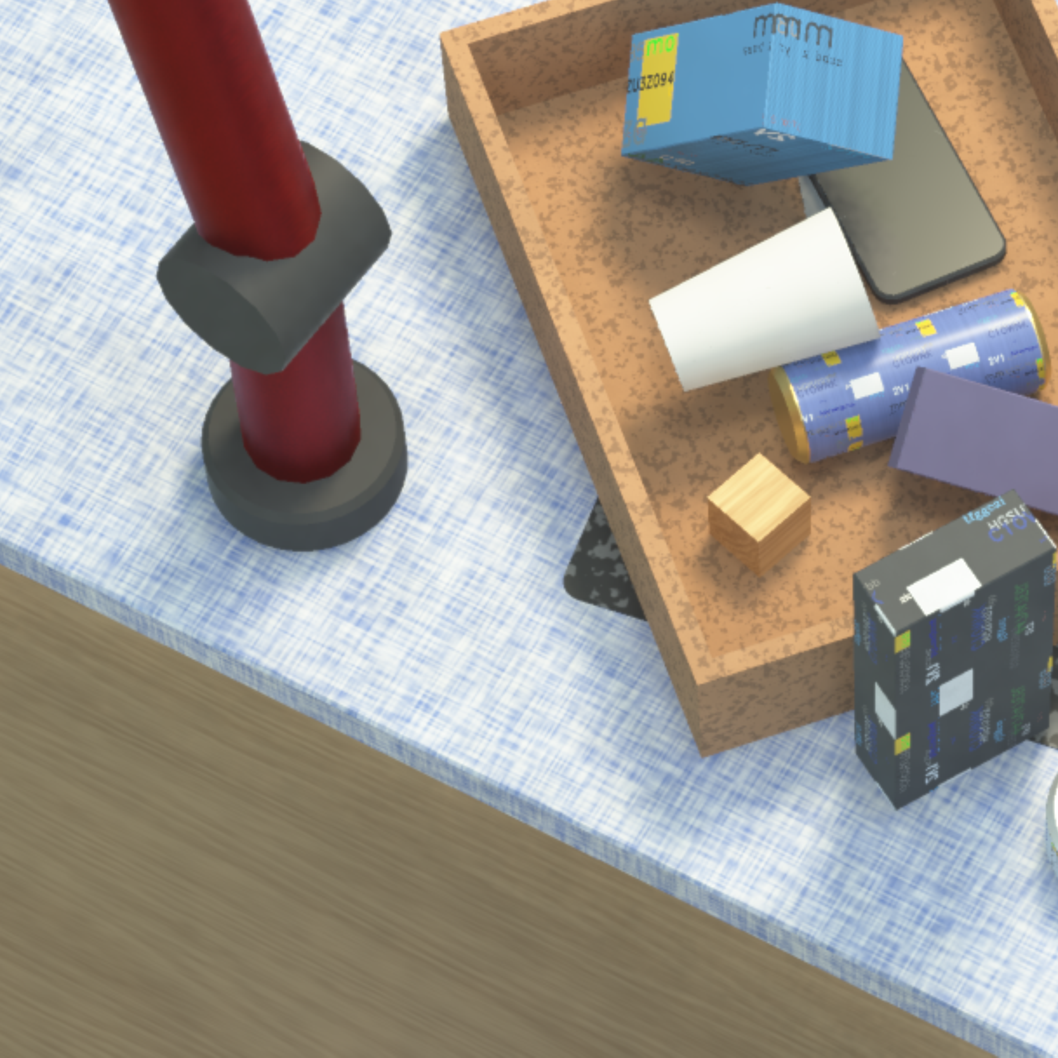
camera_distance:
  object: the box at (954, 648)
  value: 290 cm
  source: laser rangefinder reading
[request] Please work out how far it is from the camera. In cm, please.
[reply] 290 cm
